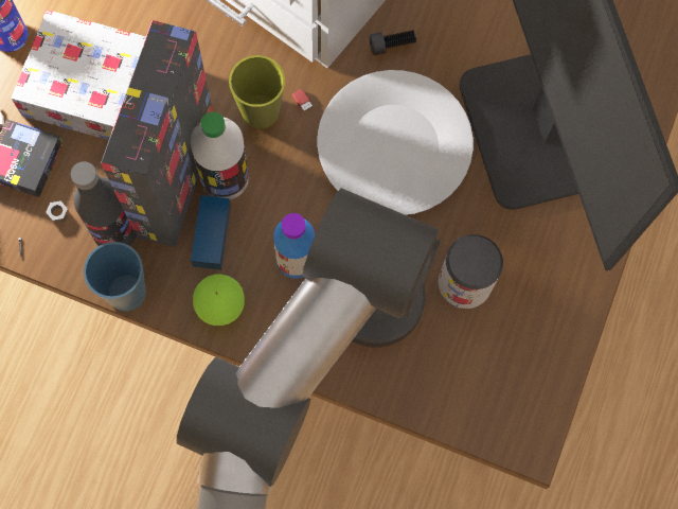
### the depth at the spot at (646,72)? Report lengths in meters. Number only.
1.72

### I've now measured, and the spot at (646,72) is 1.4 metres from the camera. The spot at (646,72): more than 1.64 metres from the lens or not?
no

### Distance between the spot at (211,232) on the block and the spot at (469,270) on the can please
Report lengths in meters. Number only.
0.29

